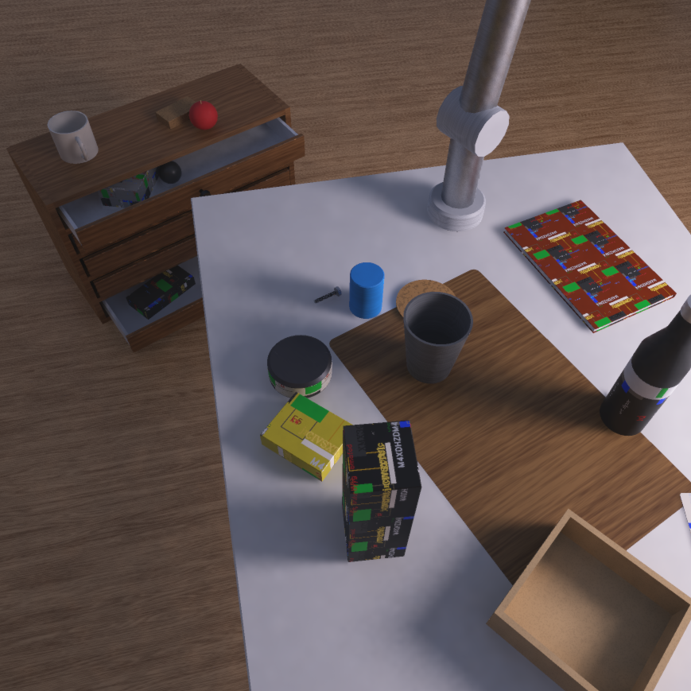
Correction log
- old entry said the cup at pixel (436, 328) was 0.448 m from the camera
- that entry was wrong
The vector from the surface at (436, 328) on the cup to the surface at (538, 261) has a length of 0.239 m.
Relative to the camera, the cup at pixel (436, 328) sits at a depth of 0.874 m.
